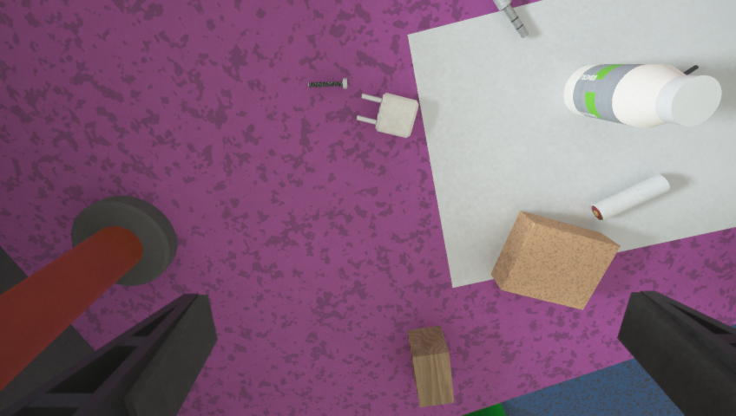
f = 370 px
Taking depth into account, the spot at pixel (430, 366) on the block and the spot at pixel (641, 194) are 27 cm apart.
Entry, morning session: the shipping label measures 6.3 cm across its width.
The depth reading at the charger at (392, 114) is 32 cm.
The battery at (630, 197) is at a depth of 35 cm.
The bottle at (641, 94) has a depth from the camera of 25 cm.
